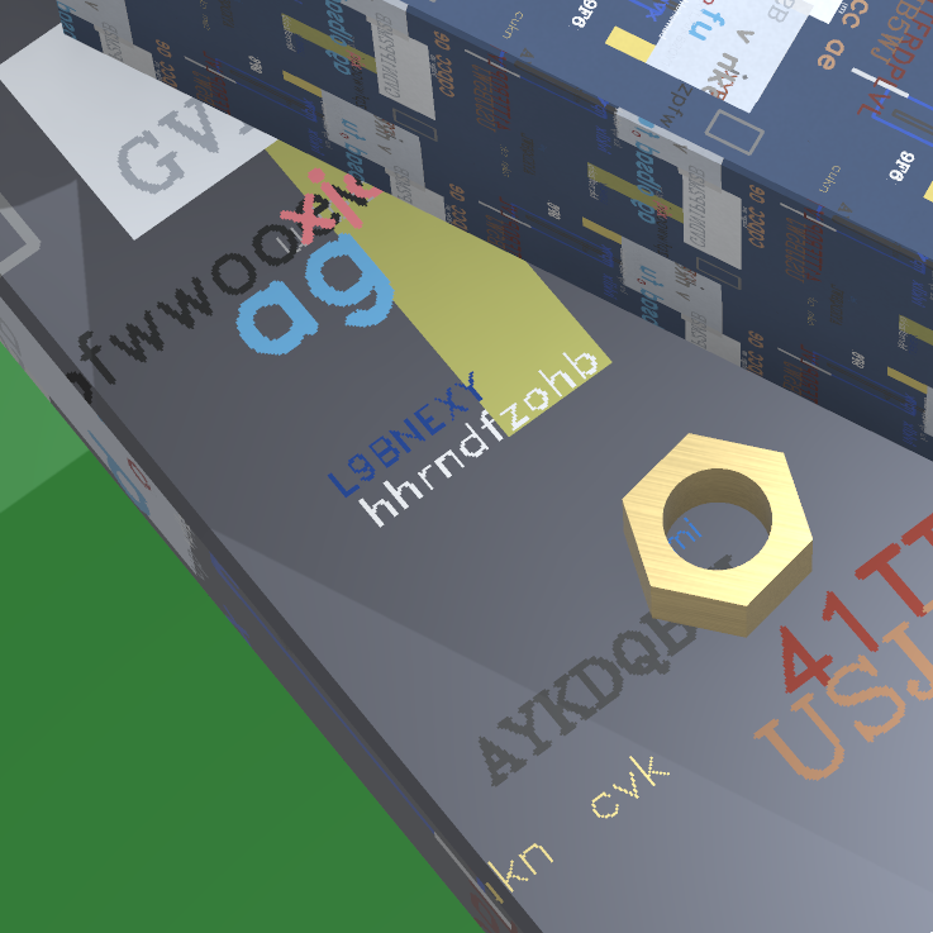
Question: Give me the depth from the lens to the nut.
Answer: Approx. 942mm

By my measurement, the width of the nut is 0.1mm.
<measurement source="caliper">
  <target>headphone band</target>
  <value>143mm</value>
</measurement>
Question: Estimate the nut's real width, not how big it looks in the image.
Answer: About 27mm, going by the photo. Is 0.1mm a typo?

